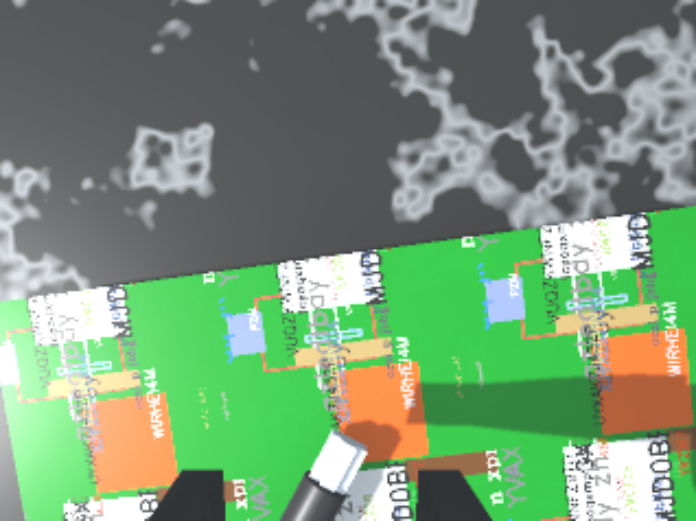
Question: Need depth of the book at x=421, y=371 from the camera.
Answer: Roughly 166 millimeters.

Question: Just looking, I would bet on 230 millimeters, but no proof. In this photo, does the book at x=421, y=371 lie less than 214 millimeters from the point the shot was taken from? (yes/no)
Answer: Yes.

